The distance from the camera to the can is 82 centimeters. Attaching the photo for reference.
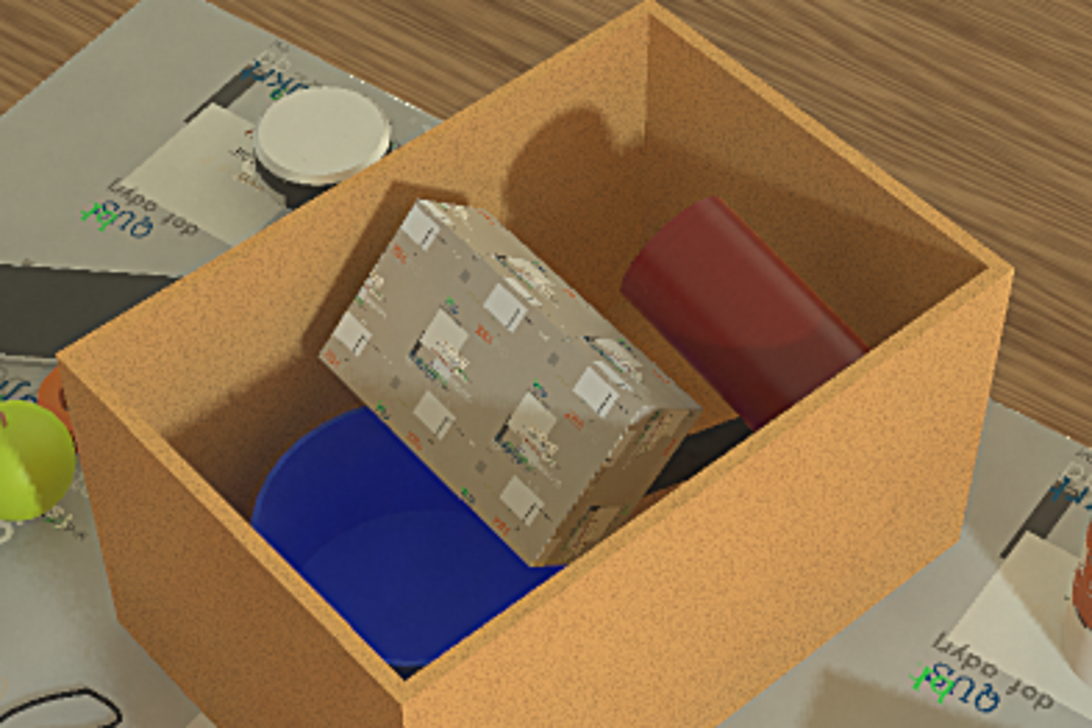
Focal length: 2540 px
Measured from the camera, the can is 82 centimeters away.
